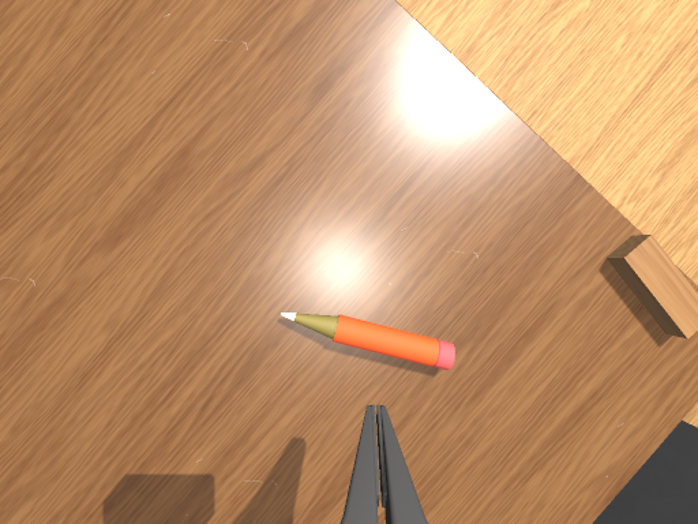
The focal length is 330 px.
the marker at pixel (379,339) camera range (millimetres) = 199
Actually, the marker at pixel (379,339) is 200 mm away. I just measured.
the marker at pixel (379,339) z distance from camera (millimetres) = 200
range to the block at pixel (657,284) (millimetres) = 210
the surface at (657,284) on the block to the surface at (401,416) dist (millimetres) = 186
